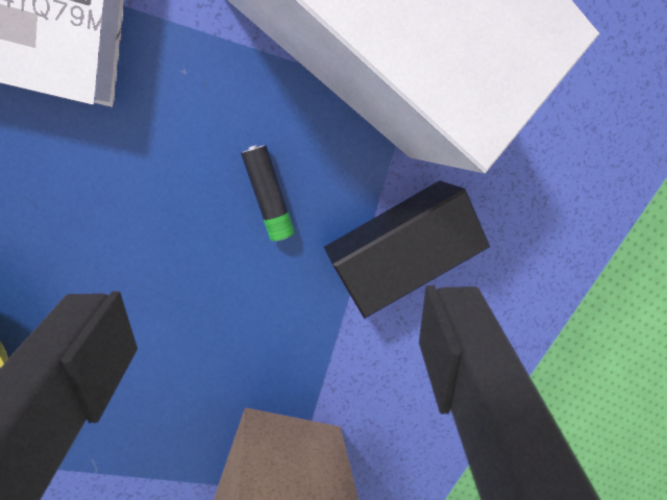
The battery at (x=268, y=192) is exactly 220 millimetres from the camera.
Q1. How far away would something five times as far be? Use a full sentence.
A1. It works out to 1100 millimetres.

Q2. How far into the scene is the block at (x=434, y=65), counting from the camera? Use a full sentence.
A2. The camera sees the block at (x=434, y=65) at a depth of 143 millimetres.

